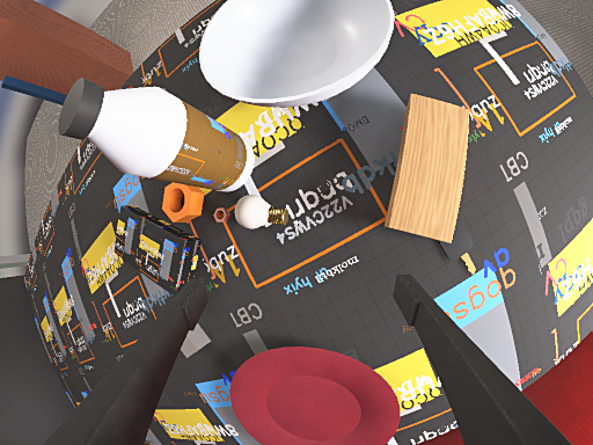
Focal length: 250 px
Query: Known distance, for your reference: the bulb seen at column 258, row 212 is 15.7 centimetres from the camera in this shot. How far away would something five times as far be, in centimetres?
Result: That comes to 78.5 centimetres.
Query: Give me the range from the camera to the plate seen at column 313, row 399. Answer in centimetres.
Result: Depth: 16.4 centimetres.
